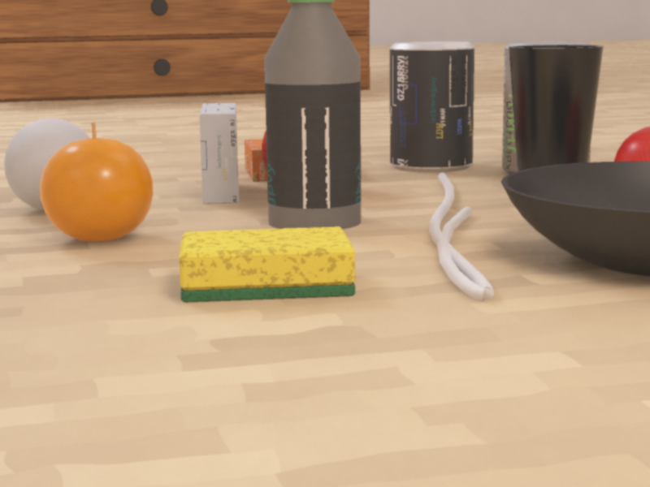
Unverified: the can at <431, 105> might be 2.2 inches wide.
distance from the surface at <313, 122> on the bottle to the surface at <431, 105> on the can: 10.5 inches
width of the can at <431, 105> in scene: 2.8 inches
